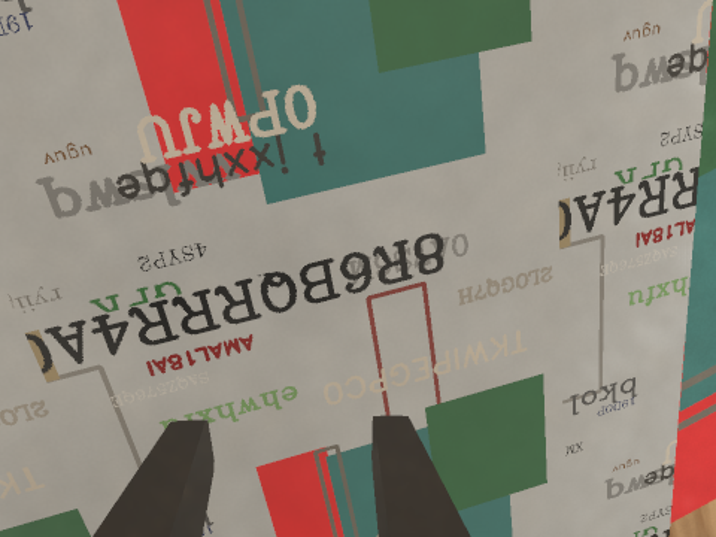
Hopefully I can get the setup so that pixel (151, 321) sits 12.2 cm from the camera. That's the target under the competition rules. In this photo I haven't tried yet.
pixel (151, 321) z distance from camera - 11.8 cm
